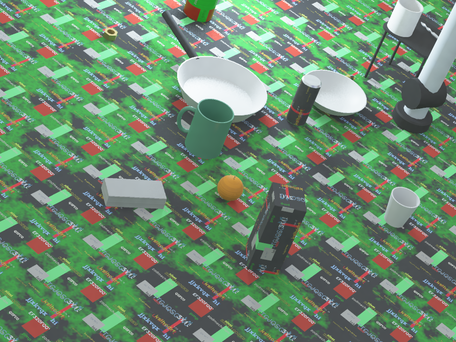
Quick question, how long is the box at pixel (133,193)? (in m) 0.14 m
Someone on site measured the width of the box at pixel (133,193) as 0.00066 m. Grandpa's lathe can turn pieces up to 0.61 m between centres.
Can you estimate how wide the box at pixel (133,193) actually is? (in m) I think there's been a mix-up: it looks like 0.07 m, not 0.00066 m.
